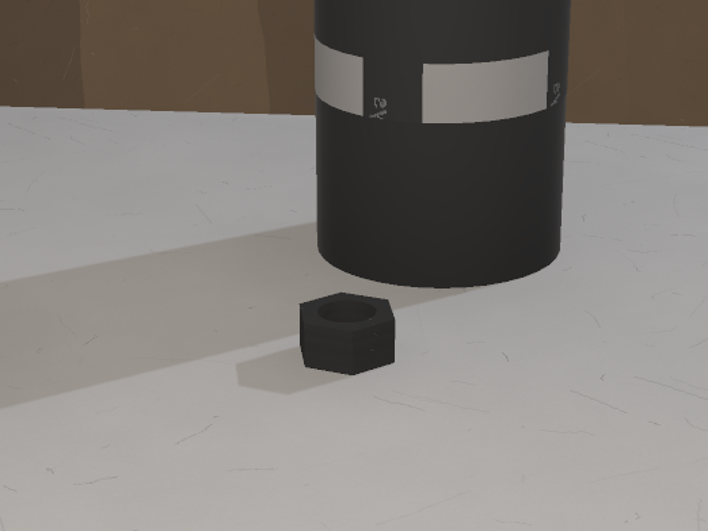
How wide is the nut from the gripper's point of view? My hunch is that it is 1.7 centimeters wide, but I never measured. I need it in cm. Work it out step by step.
Distance ≈ 39.5 cm
Edge pixels: (300, 333), (394, 333)
Size in pixels = 394 - 300 = 94 px
Focal length ≈ 1880 px
Real size = distance × size in pixels / focal length = 39.5 × 94 / 1880 = 2.0 cm
